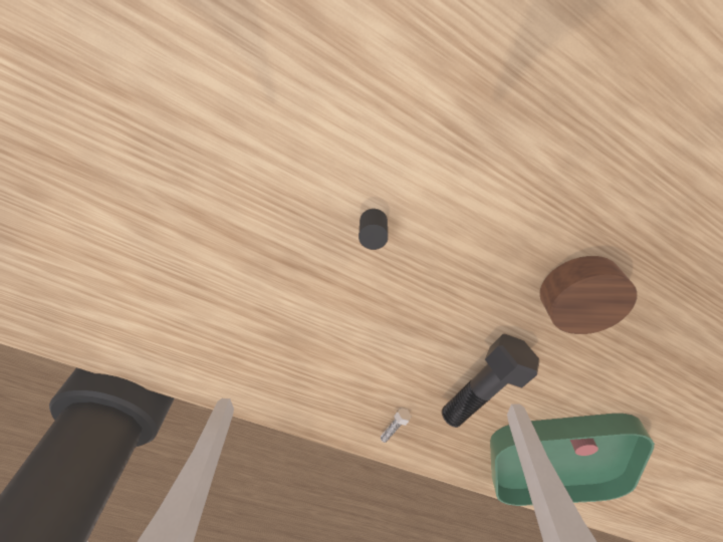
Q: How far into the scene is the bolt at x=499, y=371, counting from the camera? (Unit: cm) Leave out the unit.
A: 25.9
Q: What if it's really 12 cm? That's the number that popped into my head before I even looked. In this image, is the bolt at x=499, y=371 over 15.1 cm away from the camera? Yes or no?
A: Yes.
